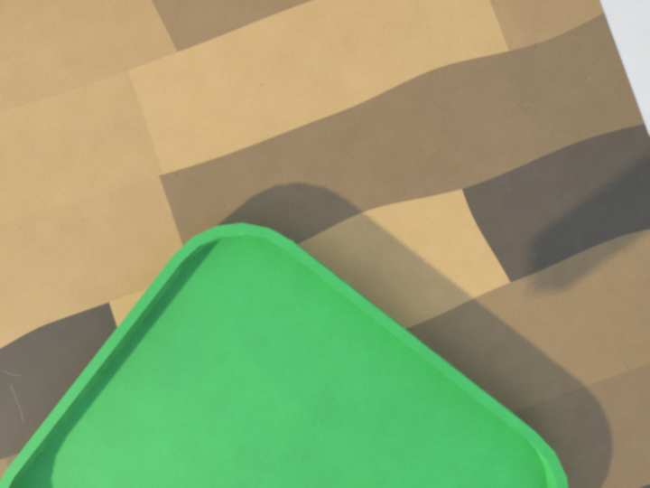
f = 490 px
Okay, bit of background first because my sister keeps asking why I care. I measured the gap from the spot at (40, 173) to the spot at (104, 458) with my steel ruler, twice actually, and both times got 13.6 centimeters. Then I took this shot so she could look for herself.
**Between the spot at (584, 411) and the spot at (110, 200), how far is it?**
24.1 centimeters

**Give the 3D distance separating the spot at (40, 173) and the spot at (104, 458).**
13.6 centimeters

